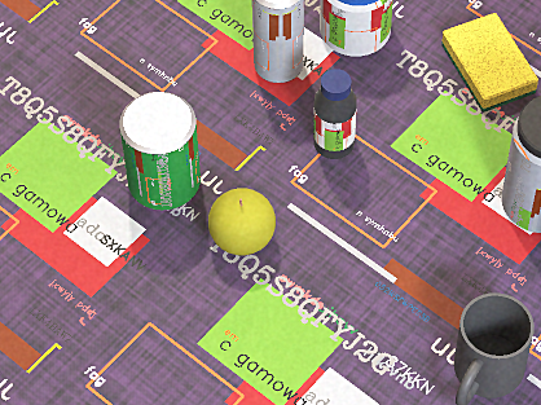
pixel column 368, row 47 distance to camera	6.1 ft
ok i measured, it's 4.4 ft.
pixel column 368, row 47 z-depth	4.4 ft
